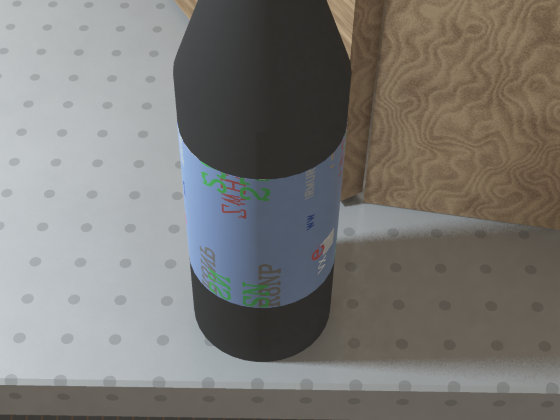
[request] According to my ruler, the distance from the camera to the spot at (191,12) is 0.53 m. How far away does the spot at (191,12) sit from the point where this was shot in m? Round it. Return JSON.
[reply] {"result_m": 0.53}
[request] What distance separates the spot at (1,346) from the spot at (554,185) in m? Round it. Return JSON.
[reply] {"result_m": 0.24}
